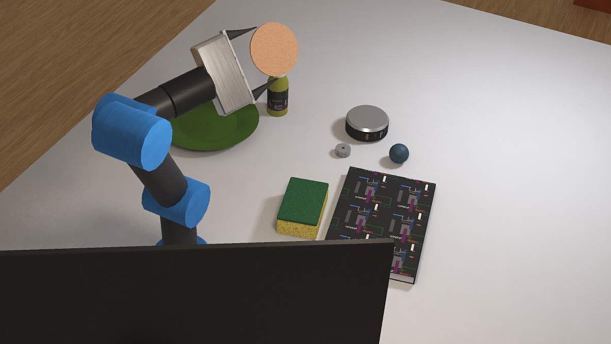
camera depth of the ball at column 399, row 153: 1.59 m
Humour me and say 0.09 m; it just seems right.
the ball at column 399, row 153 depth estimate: 1.59 m
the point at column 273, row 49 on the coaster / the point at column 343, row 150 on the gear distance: 0.28 m
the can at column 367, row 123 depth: 1.65 m
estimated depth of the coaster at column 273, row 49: 1.43 m
